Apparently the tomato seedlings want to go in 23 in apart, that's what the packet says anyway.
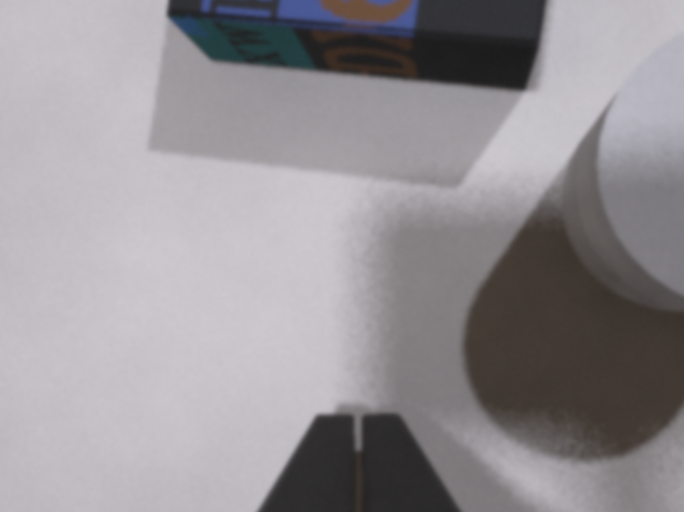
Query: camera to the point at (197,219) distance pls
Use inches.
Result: 4.8
